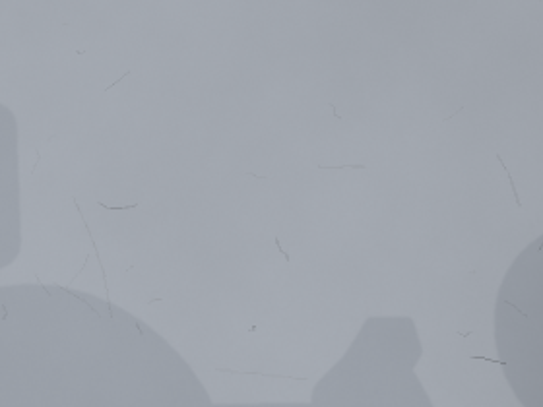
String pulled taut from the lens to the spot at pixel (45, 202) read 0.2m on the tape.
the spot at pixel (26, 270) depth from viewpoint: 0.194m
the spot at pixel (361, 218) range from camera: 0.198m
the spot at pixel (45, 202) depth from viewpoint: 0.2m
